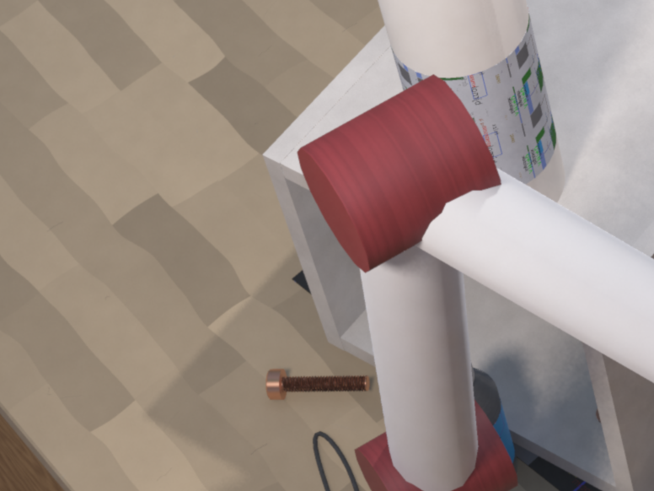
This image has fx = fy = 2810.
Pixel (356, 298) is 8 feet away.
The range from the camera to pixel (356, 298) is 8 feet.
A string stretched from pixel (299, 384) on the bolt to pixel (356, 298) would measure 0.3 feet.
